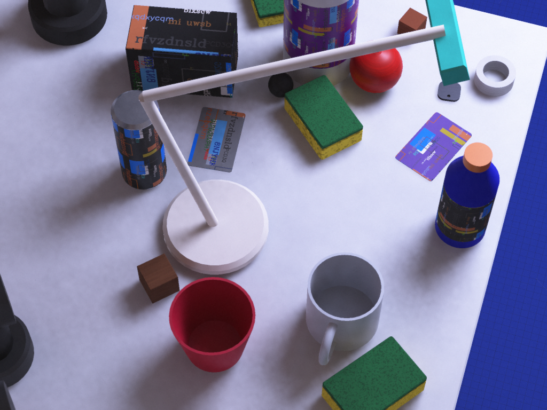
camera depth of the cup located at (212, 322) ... 1.45 m
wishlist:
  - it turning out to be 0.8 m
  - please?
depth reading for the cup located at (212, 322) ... 1.45 m
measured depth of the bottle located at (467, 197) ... 1.41 m
